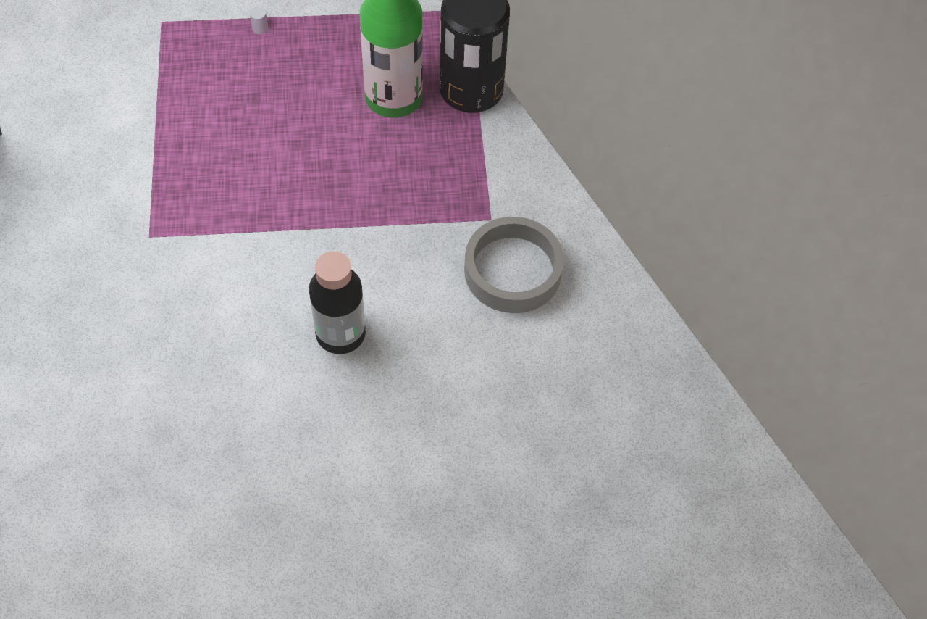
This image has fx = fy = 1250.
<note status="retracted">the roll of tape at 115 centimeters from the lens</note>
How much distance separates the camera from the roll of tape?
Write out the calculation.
Real span ≈ 9.2 cm
Opposite edges: (464, 264), (563, 264)
Apparent span = 563 − 464 = 99 px
Distance from the camera = focal length × real span ÷ apparent span = 1250 × 9.2 ÷ 99 = 116.2 cm
